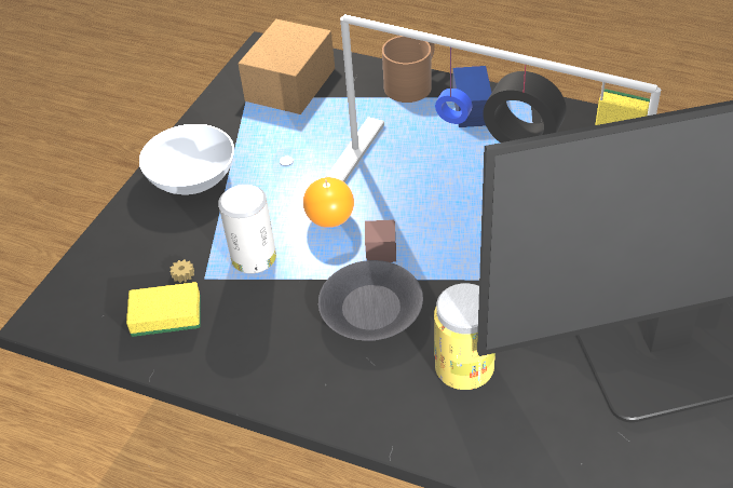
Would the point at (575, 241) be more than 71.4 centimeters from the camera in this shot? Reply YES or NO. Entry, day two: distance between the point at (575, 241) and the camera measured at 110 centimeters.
YES.

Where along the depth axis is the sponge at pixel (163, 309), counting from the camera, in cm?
139

